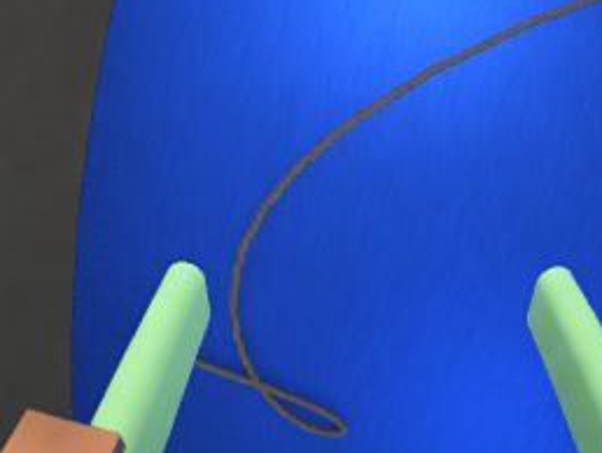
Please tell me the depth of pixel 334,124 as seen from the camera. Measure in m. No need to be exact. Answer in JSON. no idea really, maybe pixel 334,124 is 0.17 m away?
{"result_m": 0.24}
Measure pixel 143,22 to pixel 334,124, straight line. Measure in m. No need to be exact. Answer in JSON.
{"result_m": 0.11}
